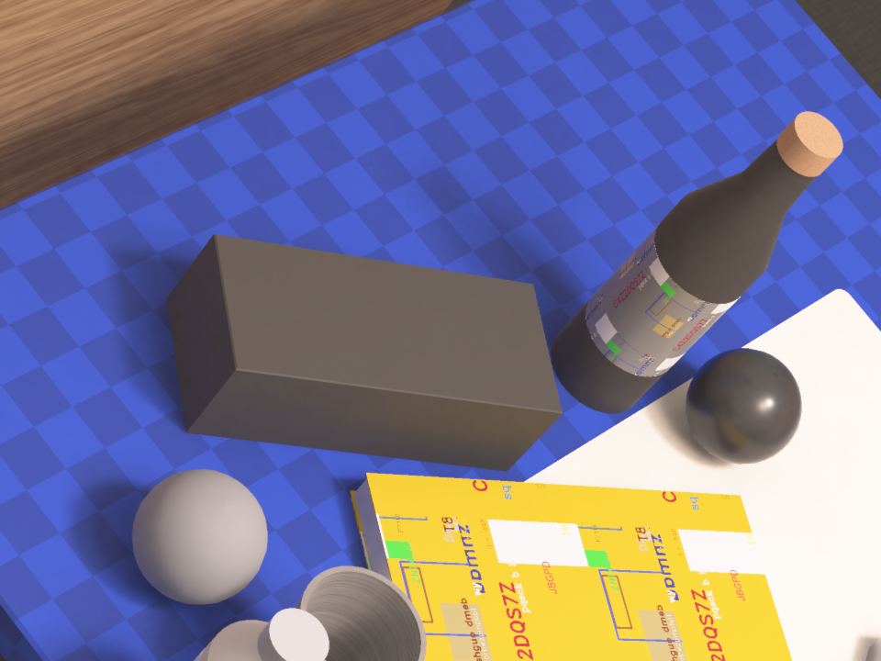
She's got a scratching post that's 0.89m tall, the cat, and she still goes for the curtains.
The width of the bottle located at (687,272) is 0.06m.
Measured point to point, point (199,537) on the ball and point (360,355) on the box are 0.16m apart.
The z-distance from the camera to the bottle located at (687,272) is 1.59m.
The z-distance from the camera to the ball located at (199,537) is 1.42m.
